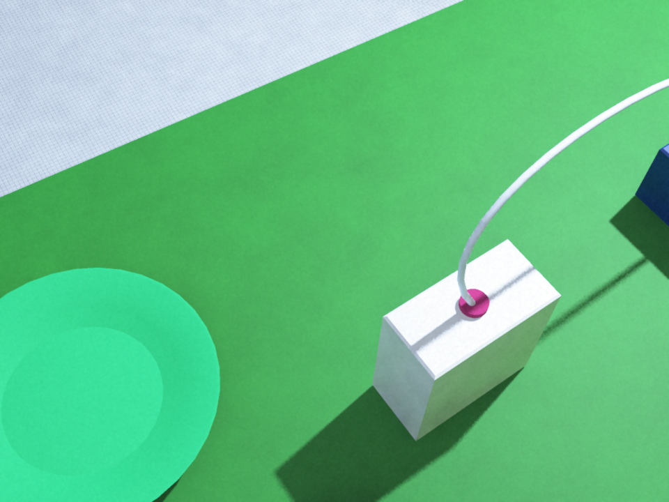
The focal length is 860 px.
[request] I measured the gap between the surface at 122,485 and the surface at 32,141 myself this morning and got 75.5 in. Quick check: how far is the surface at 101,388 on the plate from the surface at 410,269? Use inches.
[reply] 15.7 in
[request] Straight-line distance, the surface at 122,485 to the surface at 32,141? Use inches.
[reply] 75.5 in
